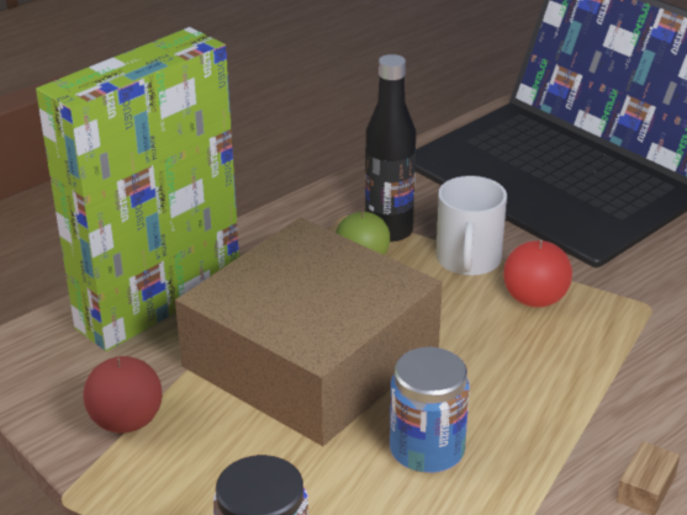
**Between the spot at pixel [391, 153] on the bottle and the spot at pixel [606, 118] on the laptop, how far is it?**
38 centimeters

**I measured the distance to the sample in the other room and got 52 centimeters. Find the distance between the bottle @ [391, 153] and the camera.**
151 centimeters

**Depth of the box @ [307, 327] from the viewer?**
130 centimeters

